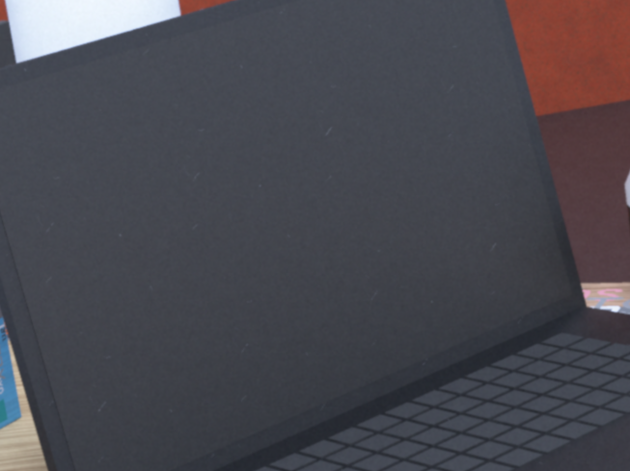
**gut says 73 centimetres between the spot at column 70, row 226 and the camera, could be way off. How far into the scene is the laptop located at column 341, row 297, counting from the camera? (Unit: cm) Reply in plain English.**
122.1cm or so.

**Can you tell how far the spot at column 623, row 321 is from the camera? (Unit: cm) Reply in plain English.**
The depth is 129.2cm.

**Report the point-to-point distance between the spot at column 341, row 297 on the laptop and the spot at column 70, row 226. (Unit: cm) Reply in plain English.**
Straight line: 16.3cm.

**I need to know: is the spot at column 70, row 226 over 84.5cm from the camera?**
Yes

